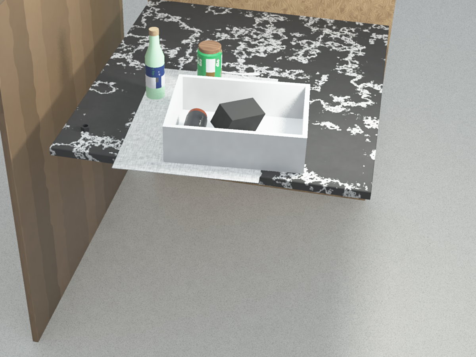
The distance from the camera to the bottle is 2.62 m.
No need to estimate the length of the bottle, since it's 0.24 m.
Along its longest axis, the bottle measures 0.24 m.
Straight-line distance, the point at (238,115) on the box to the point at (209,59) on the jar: 0.33 m.
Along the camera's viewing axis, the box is 2.49 m out.
